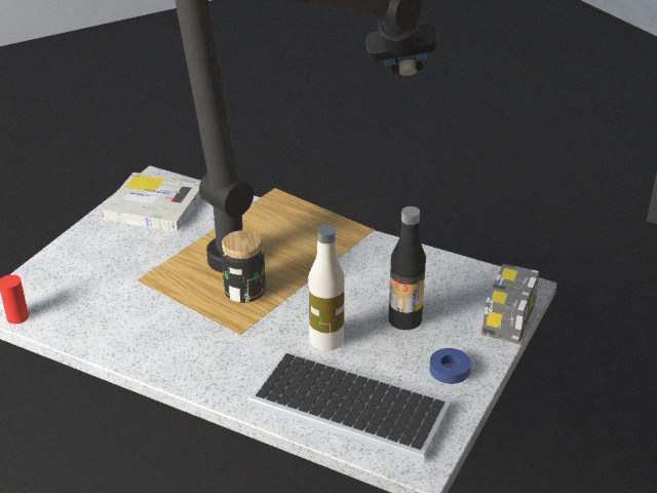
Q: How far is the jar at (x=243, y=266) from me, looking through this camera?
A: approximately 1.78 m
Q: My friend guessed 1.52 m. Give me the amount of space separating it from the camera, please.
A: approximately 1.78 m
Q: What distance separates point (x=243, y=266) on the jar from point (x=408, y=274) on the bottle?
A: approximately 0.29 m
